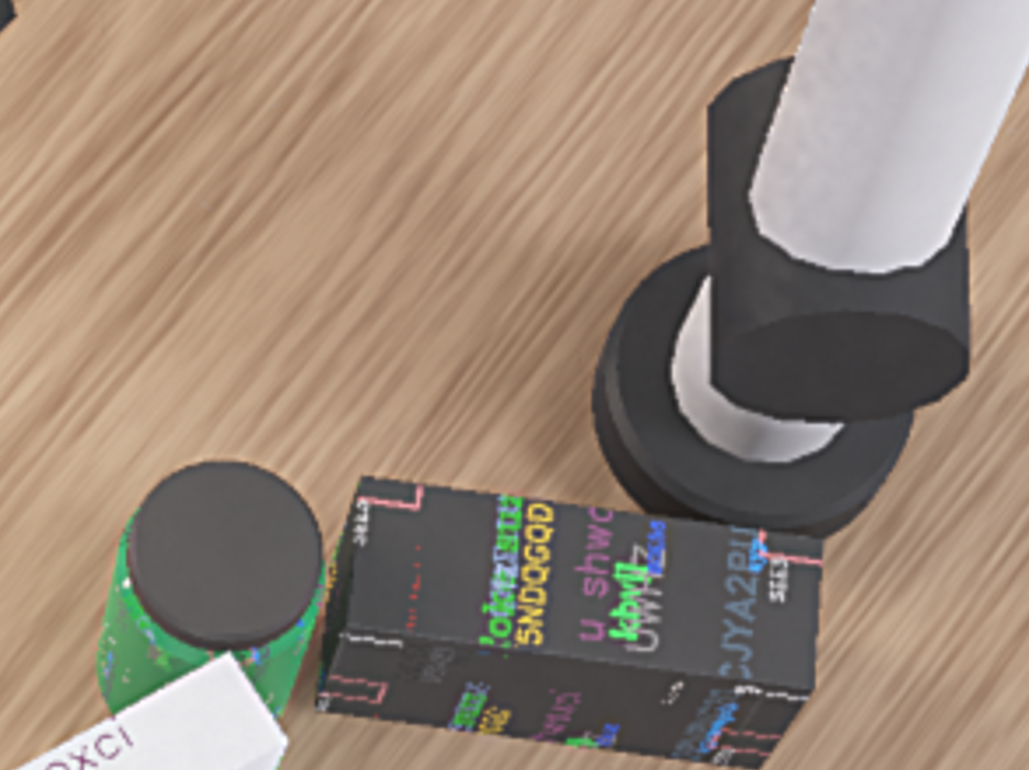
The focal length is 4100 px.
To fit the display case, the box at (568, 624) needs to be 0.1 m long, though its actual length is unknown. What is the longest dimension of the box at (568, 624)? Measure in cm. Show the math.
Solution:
Distance from the camera ≈ 150.6 cm
Endpoints: (327, 591), (812, 657)
Size in pixels = √((812 − 327)² + (657 − 591)²) = 489 px
True size = distance from the camera × size in pixels ÷ focal length = 150.6 × 489 ÷ 4100 = 18.0 cm
